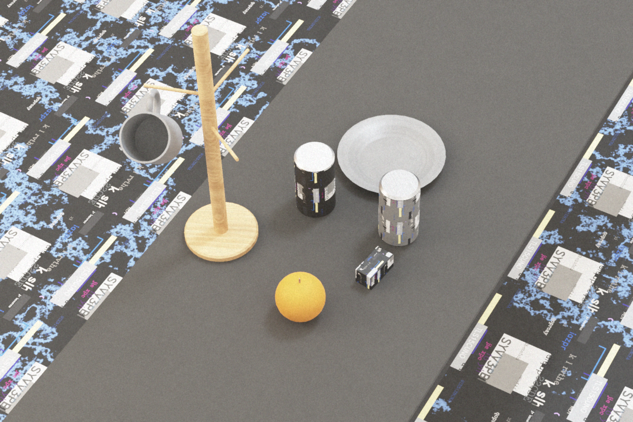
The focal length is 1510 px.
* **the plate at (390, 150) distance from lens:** 2.6 metres.
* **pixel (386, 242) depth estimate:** 2.5 metres.
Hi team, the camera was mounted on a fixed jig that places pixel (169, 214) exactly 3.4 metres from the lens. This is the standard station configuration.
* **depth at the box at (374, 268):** 2.4 metres.
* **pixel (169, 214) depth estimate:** 3.4 metres.
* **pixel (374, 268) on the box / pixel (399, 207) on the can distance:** 0.1 metres.
